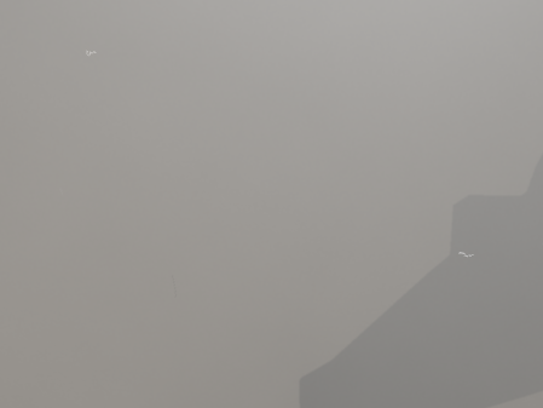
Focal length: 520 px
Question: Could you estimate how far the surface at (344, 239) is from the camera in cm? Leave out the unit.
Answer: 11.9

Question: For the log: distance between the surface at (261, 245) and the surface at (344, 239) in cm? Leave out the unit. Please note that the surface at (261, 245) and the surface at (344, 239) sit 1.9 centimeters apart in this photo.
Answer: 1.9

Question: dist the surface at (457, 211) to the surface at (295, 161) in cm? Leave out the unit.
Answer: 3.8

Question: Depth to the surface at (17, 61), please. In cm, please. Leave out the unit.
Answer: 11.6

